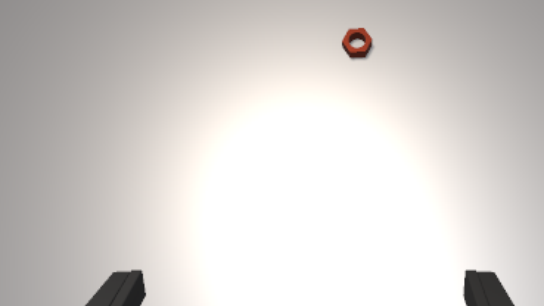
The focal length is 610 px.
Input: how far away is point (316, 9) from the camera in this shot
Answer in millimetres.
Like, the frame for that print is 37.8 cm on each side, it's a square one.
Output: 393
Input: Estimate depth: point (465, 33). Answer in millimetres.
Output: 373
